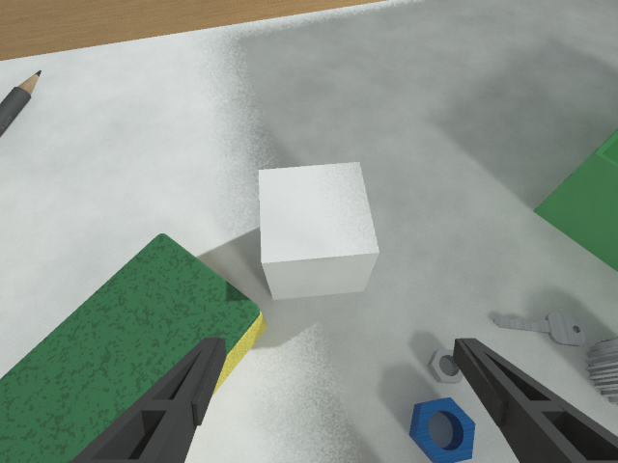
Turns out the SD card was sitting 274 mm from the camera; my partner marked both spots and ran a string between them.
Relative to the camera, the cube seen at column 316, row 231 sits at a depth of 164 mm.
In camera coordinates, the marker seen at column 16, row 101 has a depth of 277 mm.
